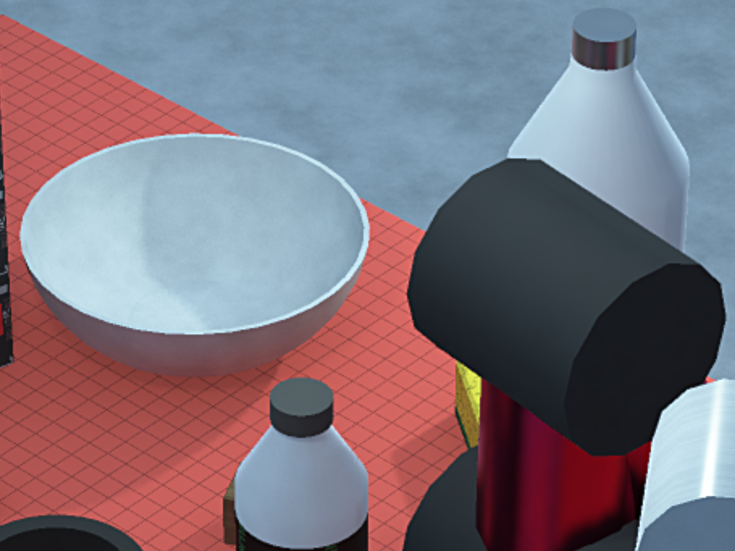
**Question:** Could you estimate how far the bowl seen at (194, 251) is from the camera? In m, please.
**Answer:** around 2.42 meters

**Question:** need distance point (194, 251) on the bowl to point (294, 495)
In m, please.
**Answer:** around 0.38 meters

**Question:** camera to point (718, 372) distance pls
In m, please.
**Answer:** around 3.59 meters

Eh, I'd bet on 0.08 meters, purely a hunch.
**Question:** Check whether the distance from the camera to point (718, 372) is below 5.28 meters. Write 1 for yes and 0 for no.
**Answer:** 1

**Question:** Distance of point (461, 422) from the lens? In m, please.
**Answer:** around 2.3 meters

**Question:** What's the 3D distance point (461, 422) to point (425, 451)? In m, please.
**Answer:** around 0.03 meters

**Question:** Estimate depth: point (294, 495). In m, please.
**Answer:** around 2.06 meters

